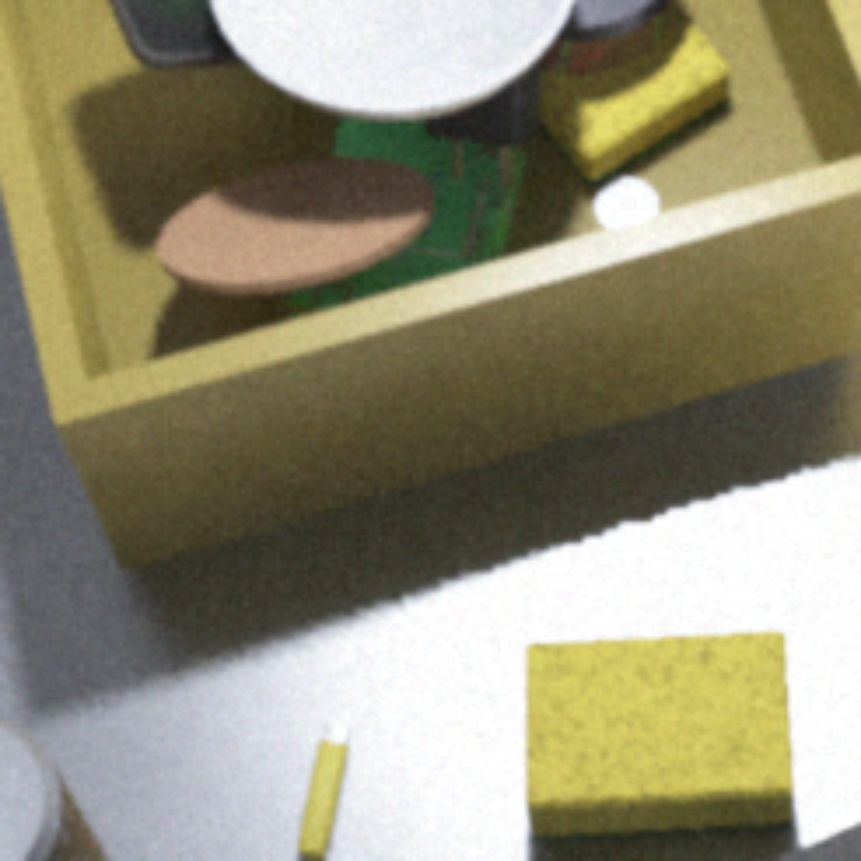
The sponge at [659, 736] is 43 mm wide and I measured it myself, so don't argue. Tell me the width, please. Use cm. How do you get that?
Physical size ≈ 4.3 cm (from the question)
Answer: 4.3 cm
